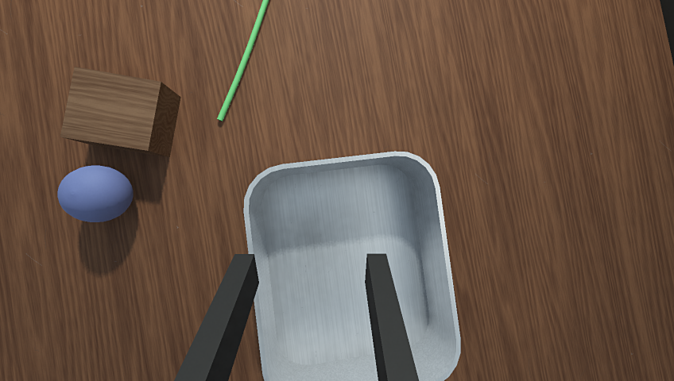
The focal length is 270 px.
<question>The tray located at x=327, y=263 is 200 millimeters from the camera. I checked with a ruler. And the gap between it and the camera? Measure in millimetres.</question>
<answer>200 millimetres.</answer>
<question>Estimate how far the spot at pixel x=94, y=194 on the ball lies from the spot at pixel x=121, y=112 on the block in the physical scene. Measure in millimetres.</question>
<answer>~52 millimetres.</answer>
